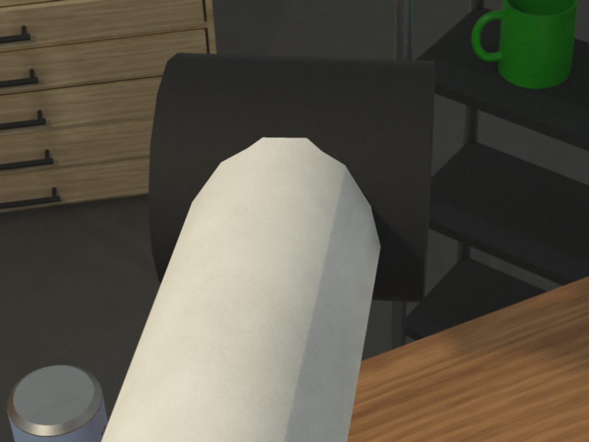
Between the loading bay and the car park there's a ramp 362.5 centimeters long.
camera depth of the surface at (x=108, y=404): 220.2 centimeters
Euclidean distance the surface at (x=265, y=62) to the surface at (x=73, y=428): 33.7 centimeters
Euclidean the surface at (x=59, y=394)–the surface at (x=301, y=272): 39.9 centimeters
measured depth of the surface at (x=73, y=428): 77.6 centimeters
